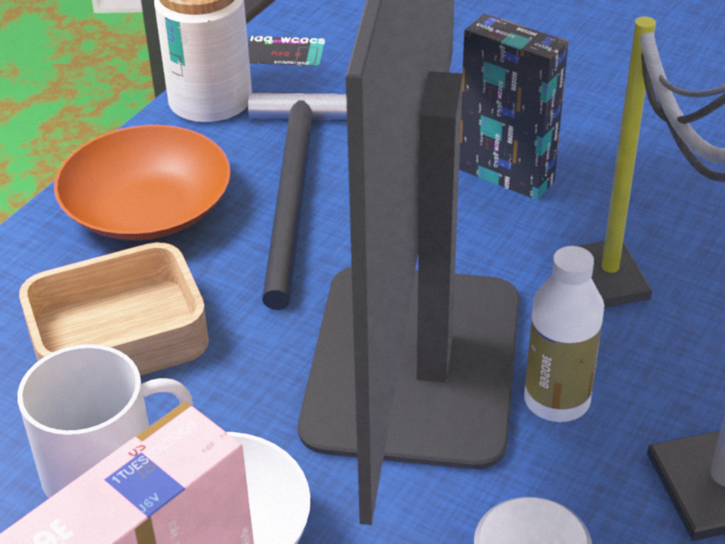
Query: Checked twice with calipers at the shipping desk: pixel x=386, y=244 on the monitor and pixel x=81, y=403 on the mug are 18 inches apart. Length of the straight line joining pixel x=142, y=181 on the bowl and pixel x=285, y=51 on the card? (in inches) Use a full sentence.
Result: In the real scene, pixel x=142, y=181 on the bowl and pixel x=285, y=51 on the card are separated by 13 inches, point to point.
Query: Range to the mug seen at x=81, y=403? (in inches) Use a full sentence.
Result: The depth of the mug seen at x=81, y=403 is 50 inches.
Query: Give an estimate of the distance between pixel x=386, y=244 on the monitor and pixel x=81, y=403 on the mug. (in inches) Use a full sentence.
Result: Going straight from pixel x=386, y=244 on the monitor to pixel x=81, y=403 on the mug covers 18 inches.
